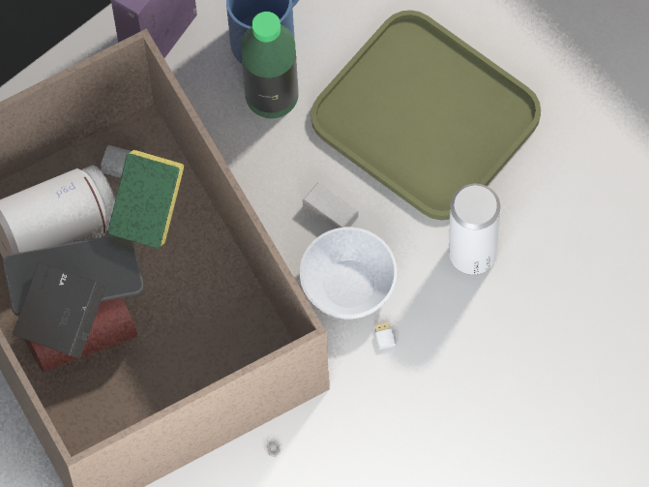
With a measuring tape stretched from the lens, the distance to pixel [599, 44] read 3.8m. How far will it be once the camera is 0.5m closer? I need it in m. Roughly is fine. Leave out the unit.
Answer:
3.3
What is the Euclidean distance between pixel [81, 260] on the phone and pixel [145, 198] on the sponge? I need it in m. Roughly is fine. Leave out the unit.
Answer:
0.1
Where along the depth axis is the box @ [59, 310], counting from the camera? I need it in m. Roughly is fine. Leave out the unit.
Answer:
3.6
